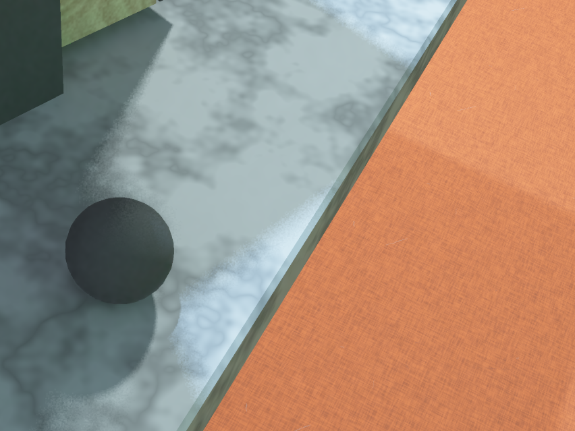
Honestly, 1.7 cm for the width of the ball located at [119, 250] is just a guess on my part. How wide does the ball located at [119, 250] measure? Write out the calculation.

Depth ≈ 24.5 cm
Opposite edges: (65, 250), (173, 250)
Span in the image = 173 − 65 = 108 px
Focal length ≈ 860 px
Real span = depth × span in the image ÷ focal length = 24.5 × 108 ÷ 860 = 3.1 cm
